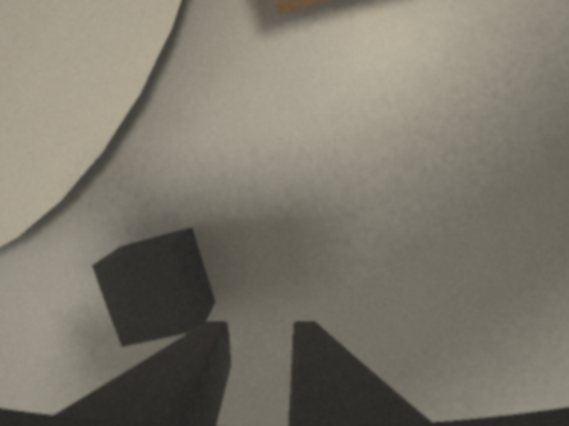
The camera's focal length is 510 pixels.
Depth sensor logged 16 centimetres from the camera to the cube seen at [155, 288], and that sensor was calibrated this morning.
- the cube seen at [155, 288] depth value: 16 centimetres.
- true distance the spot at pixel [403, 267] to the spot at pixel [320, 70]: 7.9 centimetres.
